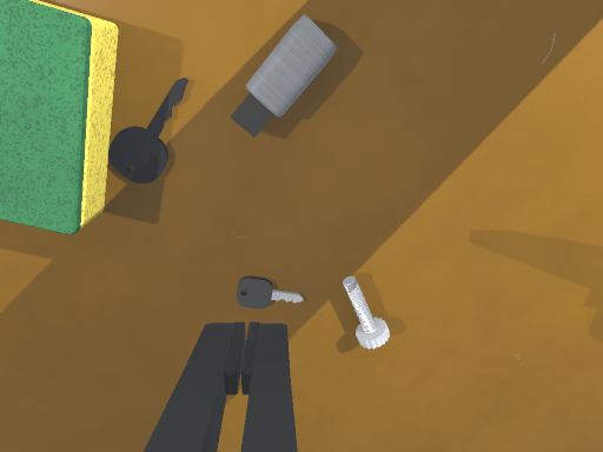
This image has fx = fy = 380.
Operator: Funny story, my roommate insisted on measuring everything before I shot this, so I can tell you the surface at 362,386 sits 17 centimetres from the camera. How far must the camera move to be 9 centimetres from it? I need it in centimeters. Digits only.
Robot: 8
